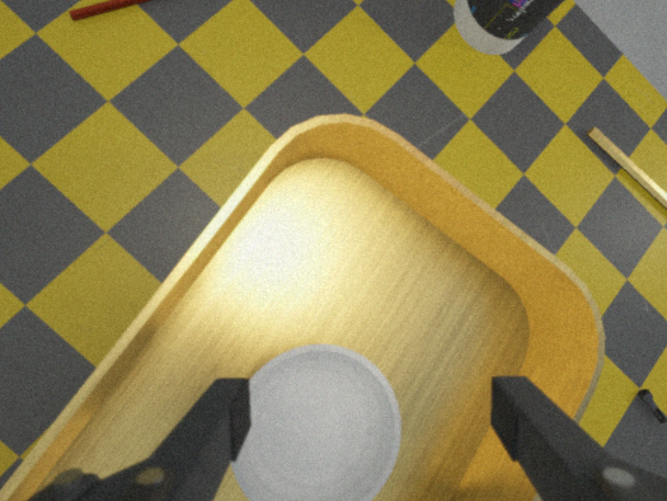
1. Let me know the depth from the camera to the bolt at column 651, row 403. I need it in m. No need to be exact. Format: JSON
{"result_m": 0.24}
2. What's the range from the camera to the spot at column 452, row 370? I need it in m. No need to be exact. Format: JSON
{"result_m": 0.22}
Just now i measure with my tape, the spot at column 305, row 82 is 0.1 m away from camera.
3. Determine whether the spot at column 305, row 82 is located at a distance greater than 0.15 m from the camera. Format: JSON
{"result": false}
